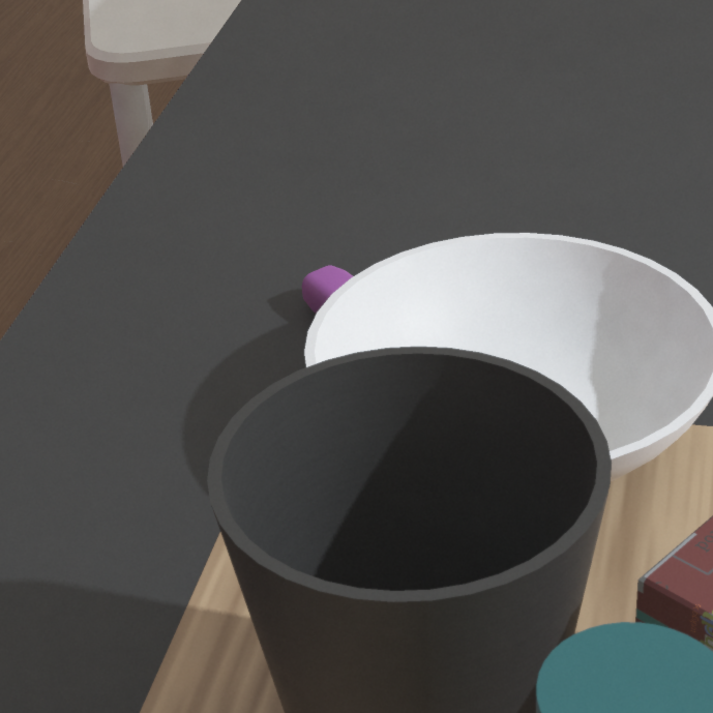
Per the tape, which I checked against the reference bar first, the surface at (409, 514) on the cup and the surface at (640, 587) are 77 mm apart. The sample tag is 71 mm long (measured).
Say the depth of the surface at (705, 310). Depth: 464 mm.
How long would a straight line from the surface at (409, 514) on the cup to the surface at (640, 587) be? According to the information above, 77 mm.
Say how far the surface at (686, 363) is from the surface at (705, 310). It comes to 17 mm.
